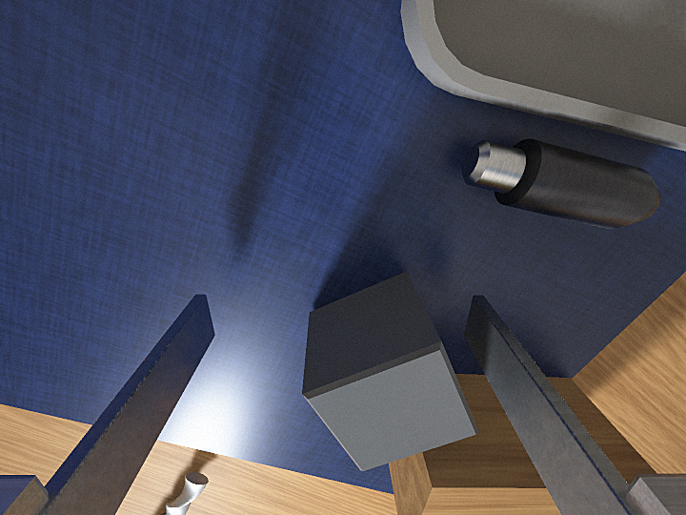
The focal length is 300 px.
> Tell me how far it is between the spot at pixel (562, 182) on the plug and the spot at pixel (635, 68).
Approx. 0.038 metres.
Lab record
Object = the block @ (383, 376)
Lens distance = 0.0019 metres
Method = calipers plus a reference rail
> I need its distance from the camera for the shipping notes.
That 0.0019 metres doesn't fit this picture. I'd estimate 0.077 metres.
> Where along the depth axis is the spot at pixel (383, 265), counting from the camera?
Approx. 0.107 metres.
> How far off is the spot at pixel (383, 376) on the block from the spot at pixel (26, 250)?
Approx. 0.12 metres.
